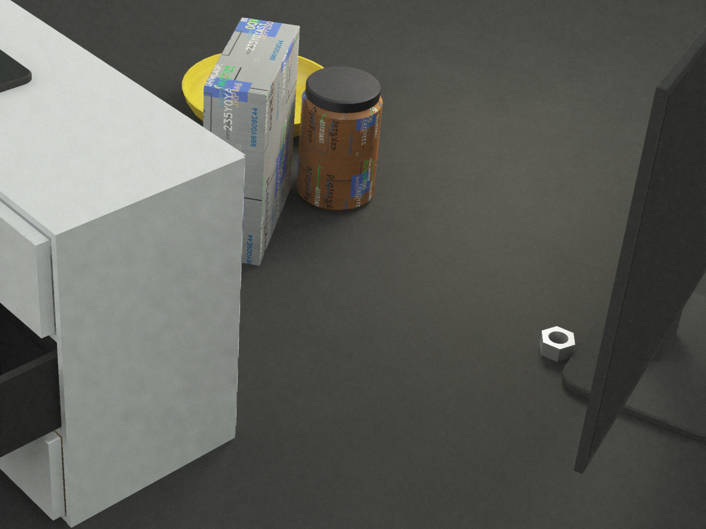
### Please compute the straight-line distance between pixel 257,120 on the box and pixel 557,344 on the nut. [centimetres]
Around 37.5 cm, point to point.

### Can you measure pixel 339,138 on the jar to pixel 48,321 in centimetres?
Straight line: 56.2 cm.

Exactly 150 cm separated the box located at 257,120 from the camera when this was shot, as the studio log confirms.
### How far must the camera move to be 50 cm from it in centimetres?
That would be 100 cm.

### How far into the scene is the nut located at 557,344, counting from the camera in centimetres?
Depth: 150.3 cm.

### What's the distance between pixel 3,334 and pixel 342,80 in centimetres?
It comes to 52.3 cm.

